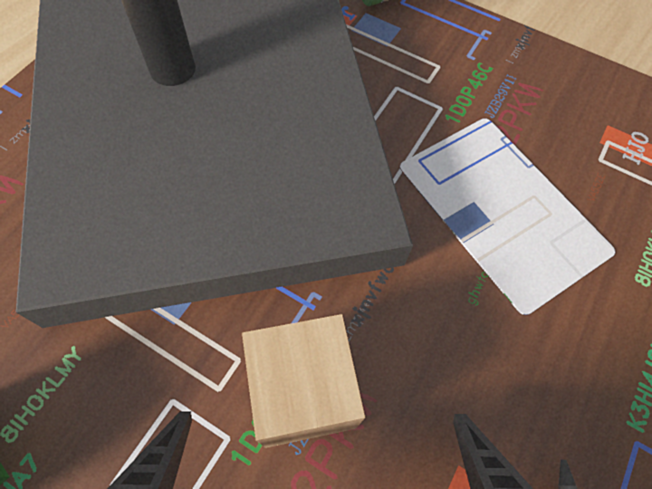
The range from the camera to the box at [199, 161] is 0.202 m.
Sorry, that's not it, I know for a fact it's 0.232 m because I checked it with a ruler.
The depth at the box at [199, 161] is 0.232 m.
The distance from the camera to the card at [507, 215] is 0.251 m.
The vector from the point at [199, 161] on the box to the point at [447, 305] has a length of 0.134 m.
